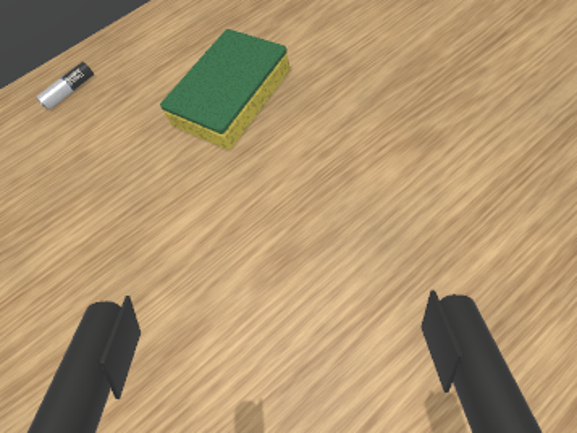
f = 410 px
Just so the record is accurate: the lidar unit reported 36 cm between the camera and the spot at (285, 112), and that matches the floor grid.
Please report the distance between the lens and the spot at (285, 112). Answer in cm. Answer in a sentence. In camera coordinates, the spot at (285, 112) has a depth of 36 cm.
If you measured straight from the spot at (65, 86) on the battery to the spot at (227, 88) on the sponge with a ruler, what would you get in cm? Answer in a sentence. In the real scene, the spot at (65, 86) on the battery and the spot at (227, 88) on the sponge are separated by 18 cm, point to point.
